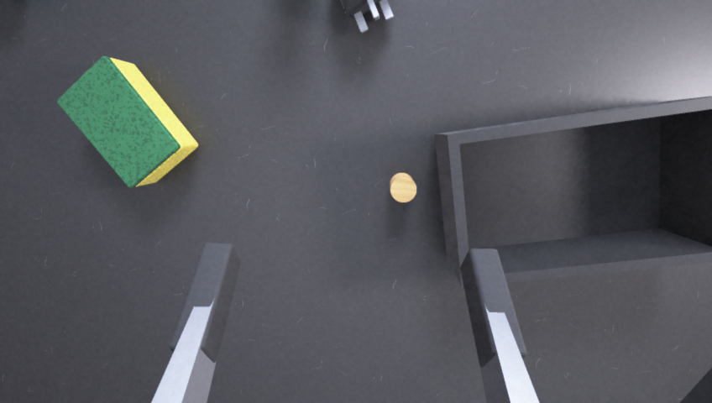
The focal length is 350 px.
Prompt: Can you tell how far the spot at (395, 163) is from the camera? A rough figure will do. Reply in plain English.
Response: The z-distance from the camera to the spot at (395, 163) is 32 centimetres.

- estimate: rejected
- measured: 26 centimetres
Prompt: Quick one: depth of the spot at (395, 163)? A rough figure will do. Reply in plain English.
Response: Relative to the camera, the spot at (395, 163) sits at a depth of 26 centimetres.

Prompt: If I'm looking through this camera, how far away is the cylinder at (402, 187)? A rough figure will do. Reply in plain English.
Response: The distance between the lens and the cylinder at (402, 187) is 24 centimetres.

